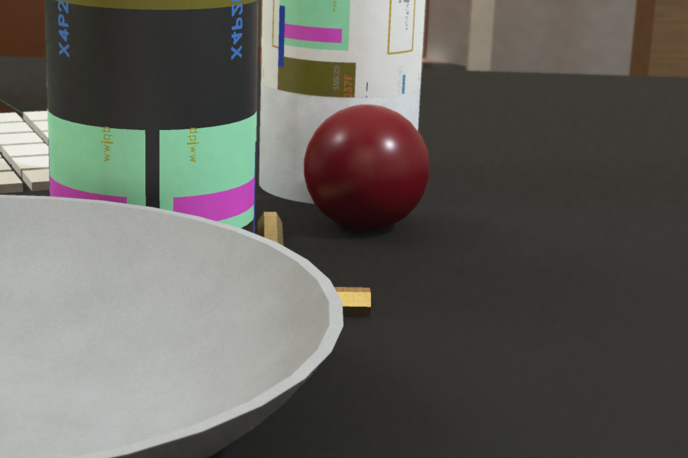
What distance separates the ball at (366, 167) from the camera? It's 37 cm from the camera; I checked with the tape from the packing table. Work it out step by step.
Depth = 37.0 cm (your figure)
So the depth is 37.0 cm.
